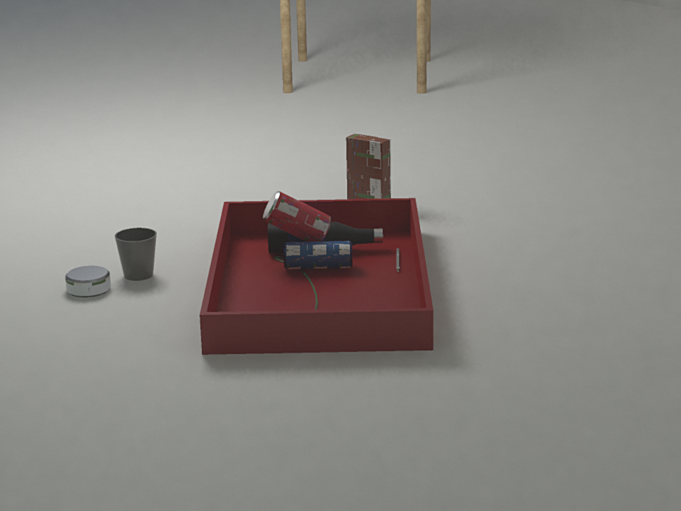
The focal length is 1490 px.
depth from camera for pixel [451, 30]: 4.94 m
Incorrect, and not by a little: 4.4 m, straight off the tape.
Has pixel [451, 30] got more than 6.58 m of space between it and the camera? No
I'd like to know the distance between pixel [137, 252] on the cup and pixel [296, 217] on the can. 0.28 m
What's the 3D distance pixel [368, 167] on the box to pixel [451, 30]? 1.64 m
